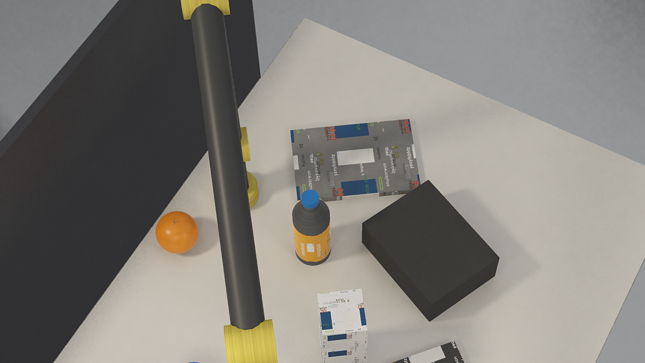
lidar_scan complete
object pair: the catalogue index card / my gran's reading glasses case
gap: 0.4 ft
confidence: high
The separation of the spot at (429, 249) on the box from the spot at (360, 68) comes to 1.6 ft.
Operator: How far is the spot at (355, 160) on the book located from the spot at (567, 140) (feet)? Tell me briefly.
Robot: 1.4 ft
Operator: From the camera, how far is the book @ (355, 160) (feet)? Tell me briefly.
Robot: 7.3 ft.
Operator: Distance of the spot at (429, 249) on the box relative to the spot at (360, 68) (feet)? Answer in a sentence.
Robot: I get 1.6 ft.
